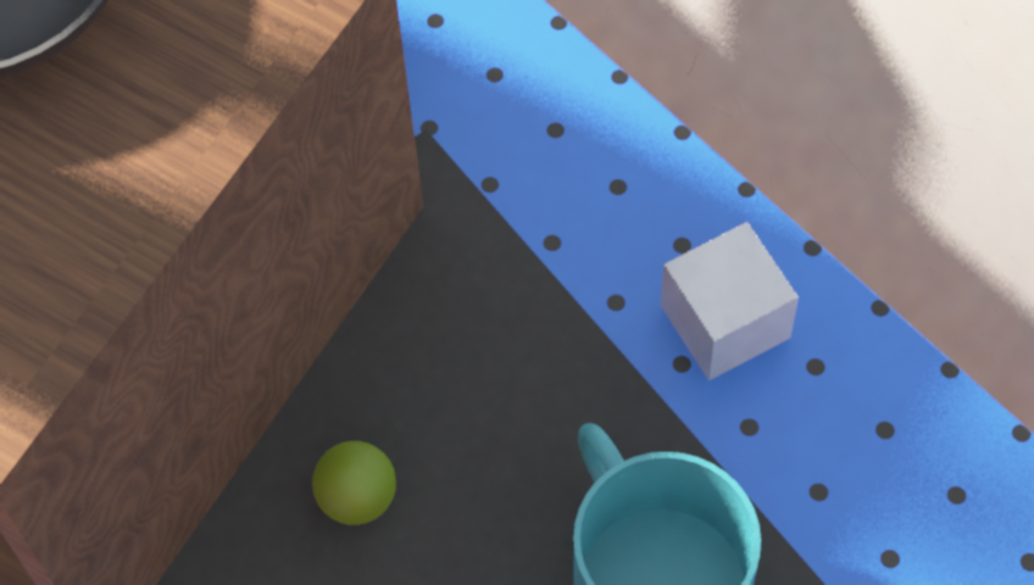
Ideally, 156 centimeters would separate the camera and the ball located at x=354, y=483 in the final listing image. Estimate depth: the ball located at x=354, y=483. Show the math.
Actual size ≈ 4.2 cm
Endpoints: (317, 464), (391, 501)
Size in the image = sqrt((391 - 317)^2 + (501 - 464)^2) = 83 px
Focal length ≈ 2290 px
Distance = focal length * actual size / size in the image = 2290 * 4.2 / 83 = 115.9 cm
